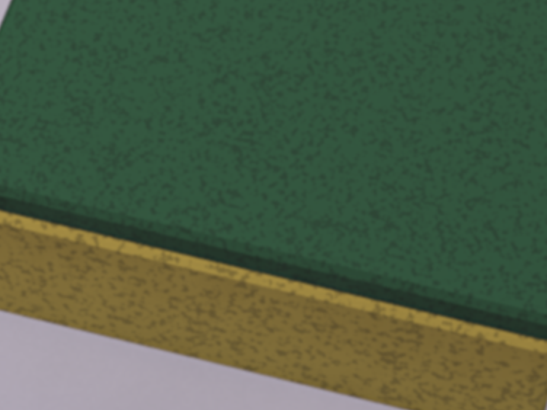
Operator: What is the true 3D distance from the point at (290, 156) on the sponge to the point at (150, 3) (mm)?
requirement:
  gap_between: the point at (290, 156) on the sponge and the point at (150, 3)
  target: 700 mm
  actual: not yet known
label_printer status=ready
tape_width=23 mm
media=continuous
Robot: roughly 33 mm
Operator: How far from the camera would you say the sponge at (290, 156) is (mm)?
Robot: roughly 313 mm
